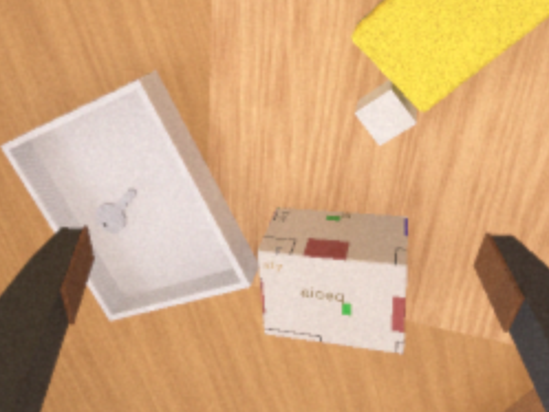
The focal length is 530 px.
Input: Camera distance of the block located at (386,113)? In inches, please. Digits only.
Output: 12
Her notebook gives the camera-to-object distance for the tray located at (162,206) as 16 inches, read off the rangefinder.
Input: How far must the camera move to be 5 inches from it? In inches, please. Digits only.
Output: 11
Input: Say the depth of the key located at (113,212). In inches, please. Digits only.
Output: 16
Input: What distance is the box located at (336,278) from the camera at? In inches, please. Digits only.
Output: 13
